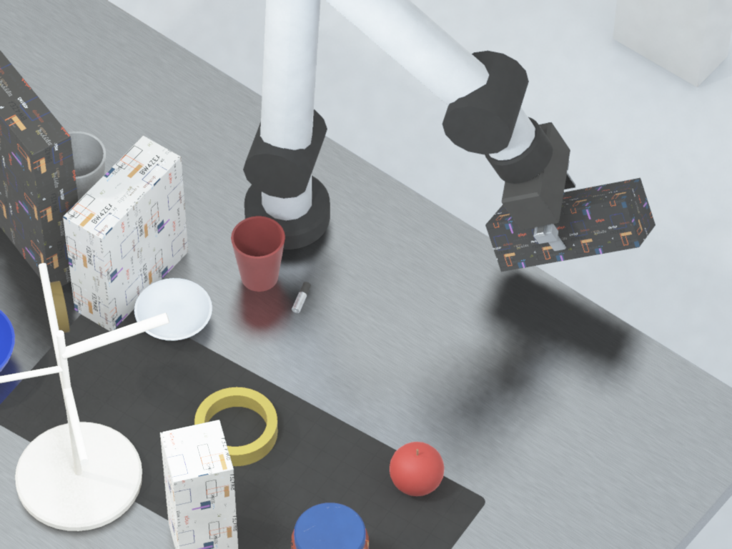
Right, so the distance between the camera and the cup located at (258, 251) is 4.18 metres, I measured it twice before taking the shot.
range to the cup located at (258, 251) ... 4.18 metres
